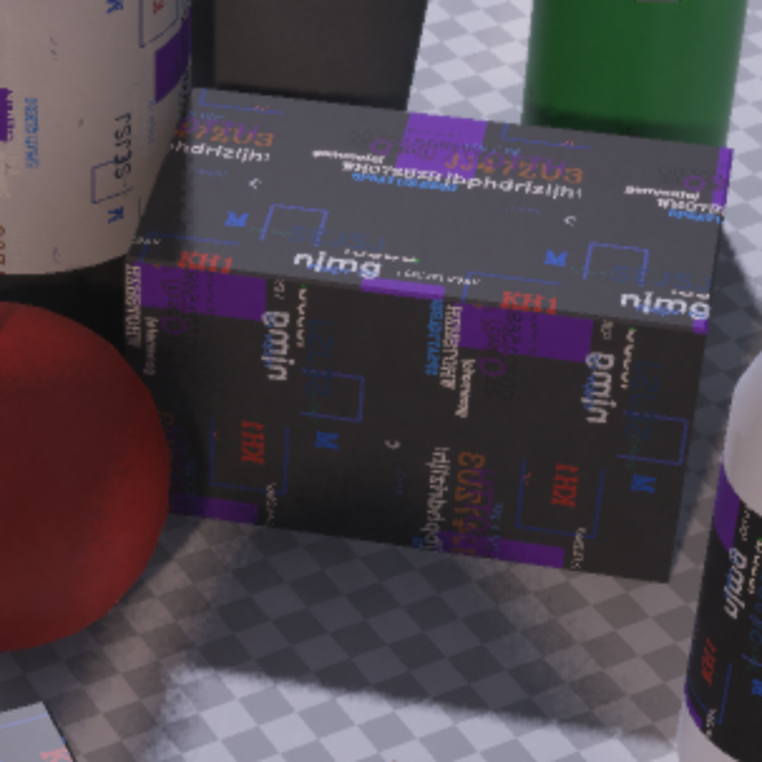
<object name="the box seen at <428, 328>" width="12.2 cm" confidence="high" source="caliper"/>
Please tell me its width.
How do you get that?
Real size = 12.2 cm (as stated)
So the width is 12.2 cm.
